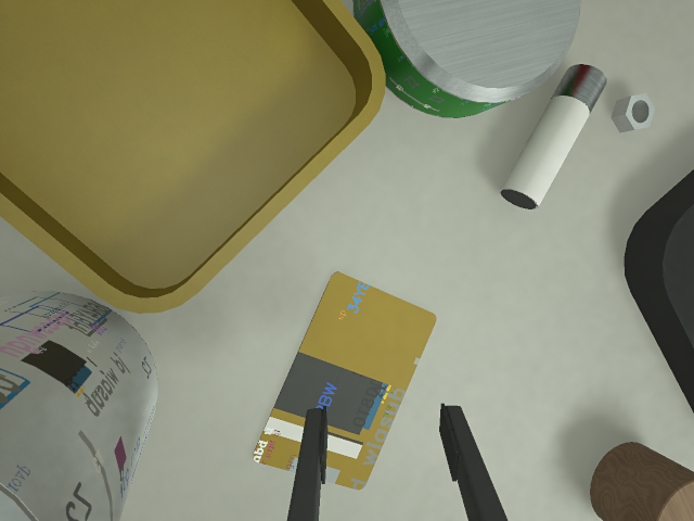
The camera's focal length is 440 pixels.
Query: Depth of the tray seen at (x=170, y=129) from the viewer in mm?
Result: 160 mm
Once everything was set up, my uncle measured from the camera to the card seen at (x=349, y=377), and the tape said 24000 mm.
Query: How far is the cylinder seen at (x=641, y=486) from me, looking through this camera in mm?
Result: 213 mm
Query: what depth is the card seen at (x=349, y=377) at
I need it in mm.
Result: I think there's been a mix-up: it looks like 191 mm, not 24000 mm.
